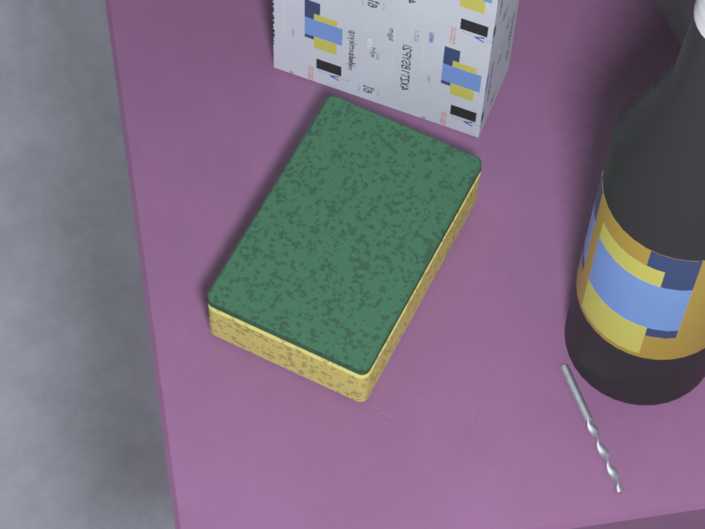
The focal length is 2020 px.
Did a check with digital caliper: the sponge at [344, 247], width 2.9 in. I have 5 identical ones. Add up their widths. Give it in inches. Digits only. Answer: 14.5
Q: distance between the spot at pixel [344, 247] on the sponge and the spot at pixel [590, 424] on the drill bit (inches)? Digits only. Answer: 4.7
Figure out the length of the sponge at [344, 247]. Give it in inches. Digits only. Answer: 4.4
